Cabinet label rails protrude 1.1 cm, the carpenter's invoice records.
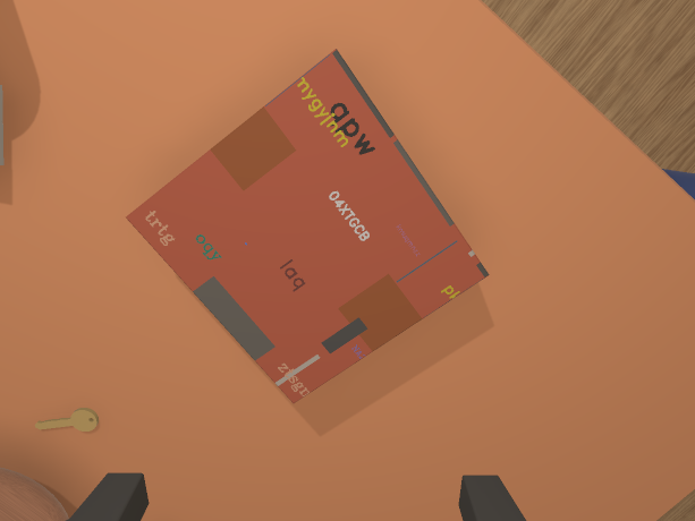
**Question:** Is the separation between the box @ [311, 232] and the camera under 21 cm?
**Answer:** no

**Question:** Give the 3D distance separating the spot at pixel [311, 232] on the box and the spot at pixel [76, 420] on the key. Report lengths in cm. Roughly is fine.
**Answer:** 27 cm

